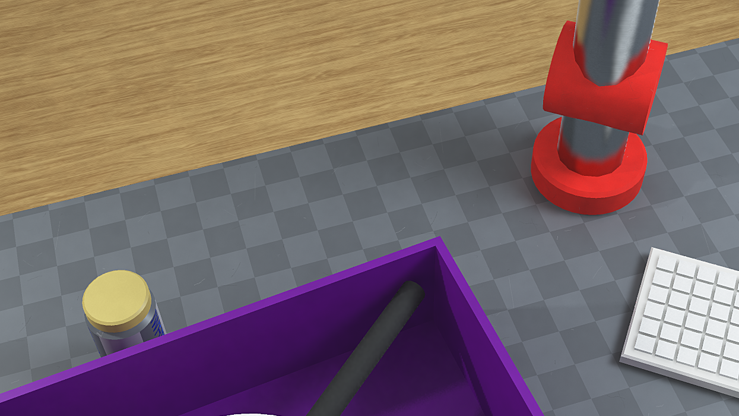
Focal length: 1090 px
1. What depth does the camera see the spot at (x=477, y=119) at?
46.6 inches.
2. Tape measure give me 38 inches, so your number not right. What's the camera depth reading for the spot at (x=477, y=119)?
38 inches.
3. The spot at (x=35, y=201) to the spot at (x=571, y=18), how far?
37.8 inches.
